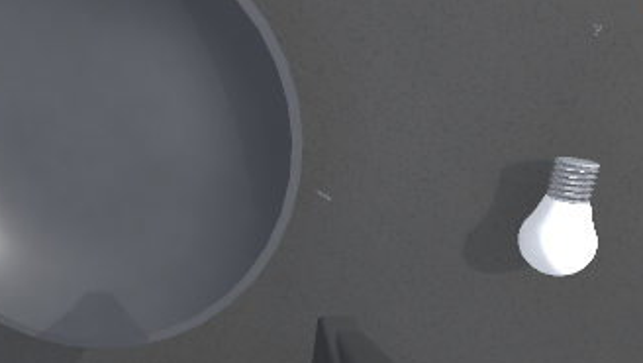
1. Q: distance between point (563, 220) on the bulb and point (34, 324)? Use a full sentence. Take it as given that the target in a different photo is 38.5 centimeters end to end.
A string stretched from point (563, 220) on the bulb to point (34, 324) would measure 16.6 centimeters.
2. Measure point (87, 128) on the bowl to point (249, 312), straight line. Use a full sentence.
From point (87, 128) on the bowl to point (249, 312) it is 8.5 centimeters.
